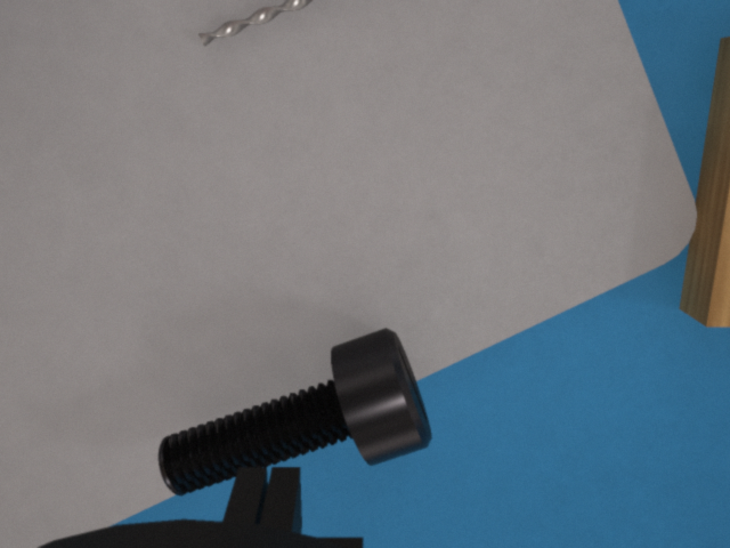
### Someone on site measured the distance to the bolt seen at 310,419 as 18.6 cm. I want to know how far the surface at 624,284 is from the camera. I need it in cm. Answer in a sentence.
In camera coordinates, the surface at 624,284 has a depth of 20.6 cm.

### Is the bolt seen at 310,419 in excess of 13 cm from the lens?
yes

